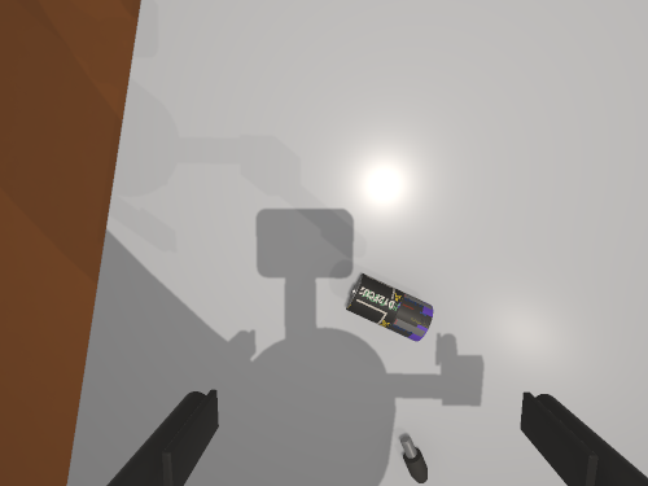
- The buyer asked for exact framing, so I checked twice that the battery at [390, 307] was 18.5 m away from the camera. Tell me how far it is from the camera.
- 18.5 m can't be right. It looks like about 18.5cm.
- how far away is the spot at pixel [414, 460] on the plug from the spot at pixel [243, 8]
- I get 31.8cm.
